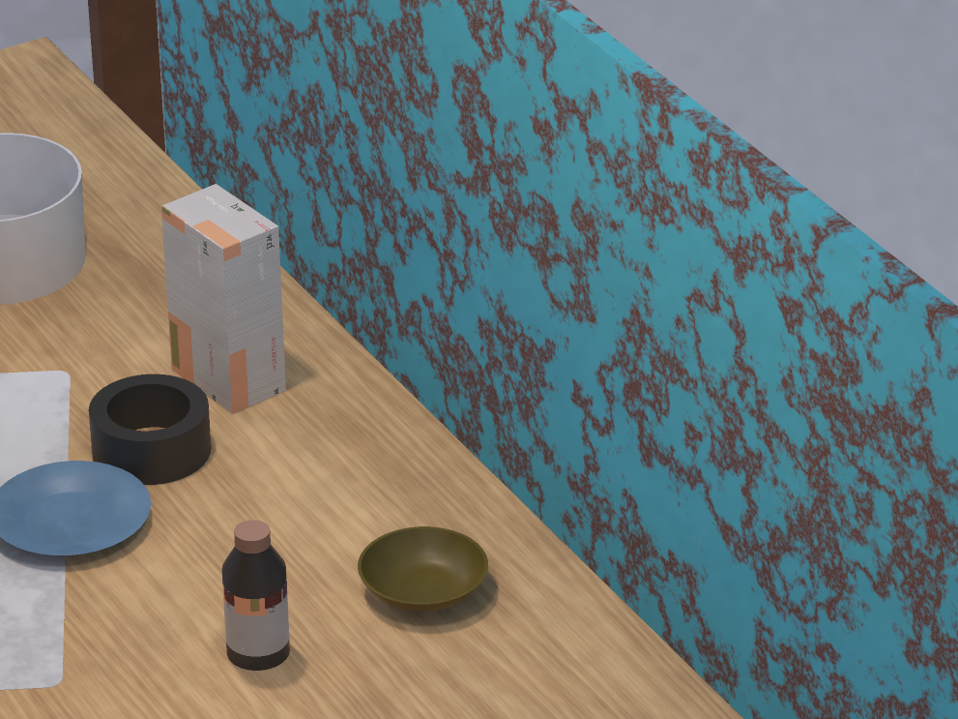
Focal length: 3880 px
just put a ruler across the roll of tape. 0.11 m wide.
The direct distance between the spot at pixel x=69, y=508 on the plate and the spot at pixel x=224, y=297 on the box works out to 0.25 m.
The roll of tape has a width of 0.11 m.
